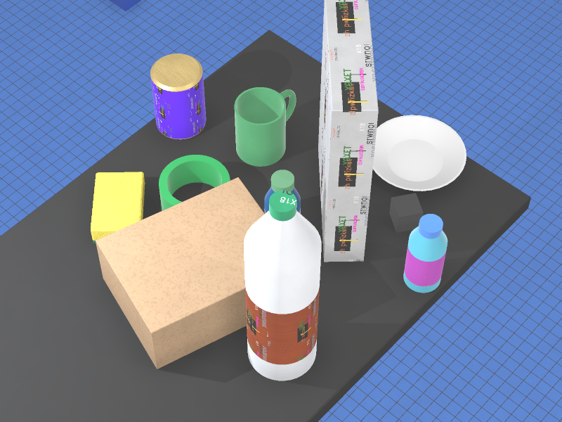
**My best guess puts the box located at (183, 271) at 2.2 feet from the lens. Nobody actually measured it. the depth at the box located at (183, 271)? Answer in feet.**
4.9

